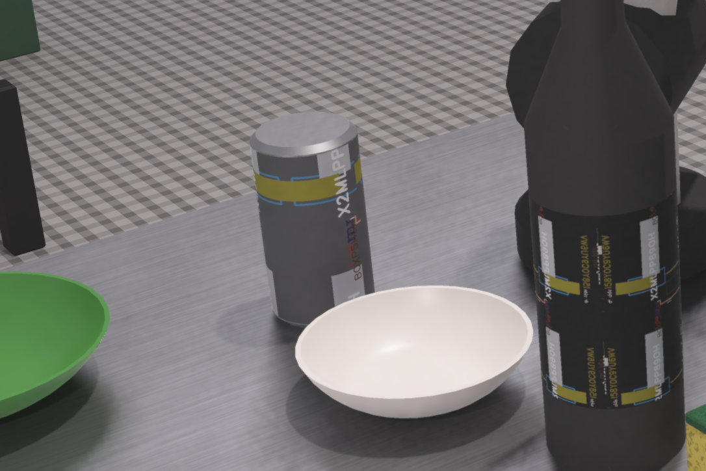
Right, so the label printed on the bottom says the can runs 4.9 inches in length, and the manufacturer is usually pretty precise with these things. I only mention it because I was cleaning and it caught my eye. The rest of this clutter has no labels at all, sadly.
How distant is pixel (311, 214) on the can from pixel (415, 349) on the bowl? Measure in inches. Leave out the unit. 4.1
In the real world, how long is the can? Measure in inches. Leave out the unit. 4.9
